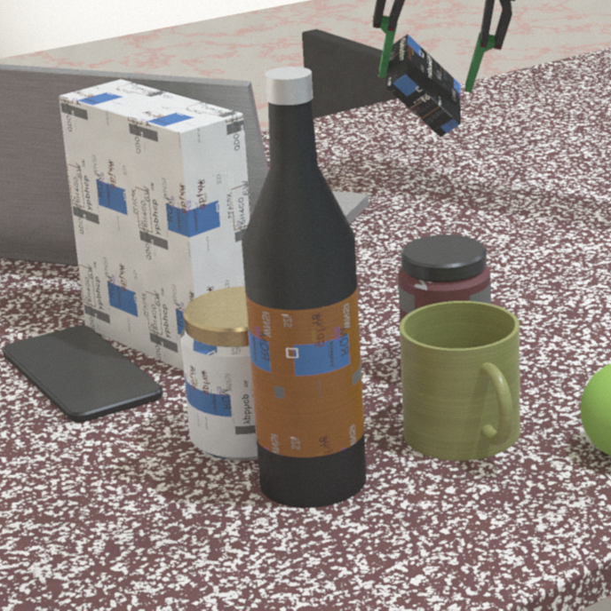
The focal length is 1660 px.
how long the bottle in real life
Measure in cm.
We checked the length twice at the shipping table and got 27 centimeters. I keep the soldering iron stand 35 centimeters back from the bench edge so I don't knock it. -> 27 centimetres
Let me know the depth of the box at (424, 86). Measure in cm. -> 147.4 centimetres
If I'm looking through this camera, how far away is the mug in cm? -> 104.9 centimetres
